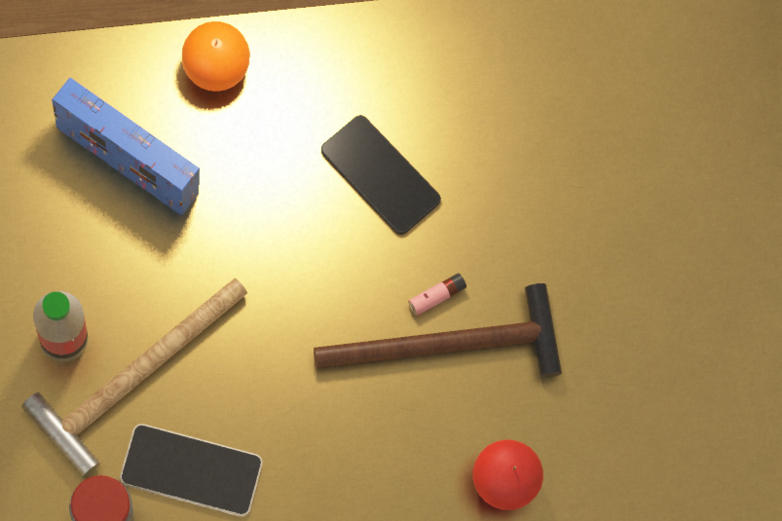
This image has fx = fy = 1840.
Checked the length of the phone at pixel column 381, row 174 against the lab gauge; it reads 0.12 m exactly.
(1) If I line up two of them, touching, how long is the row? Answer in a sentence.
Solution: It works out to 0.24 m.
